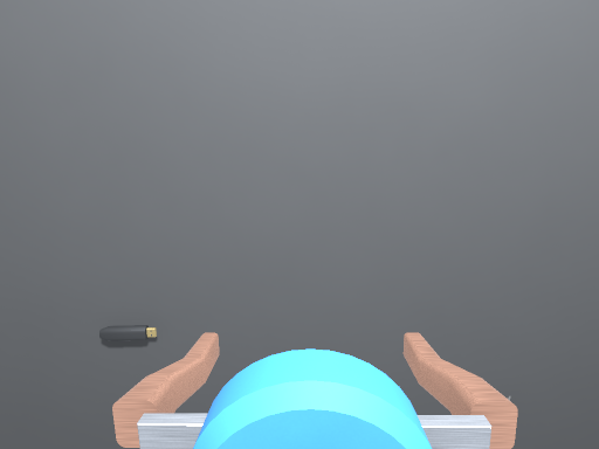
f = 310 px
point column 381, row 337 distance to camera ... 27.7 centimetres
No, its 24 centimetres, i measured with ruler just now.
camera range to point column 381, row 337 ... 24 centimetres
